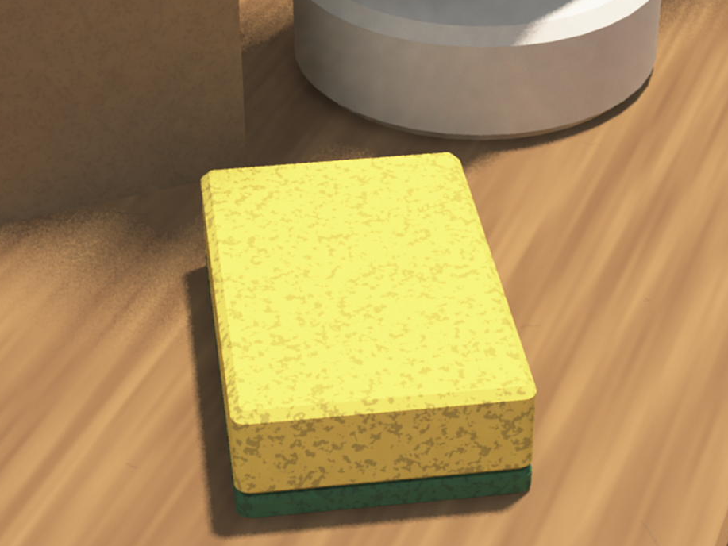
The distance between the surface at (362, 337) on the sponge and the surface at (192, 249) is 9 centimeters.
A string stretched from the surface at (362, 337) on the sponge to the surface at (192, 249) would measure 9 centimeters.
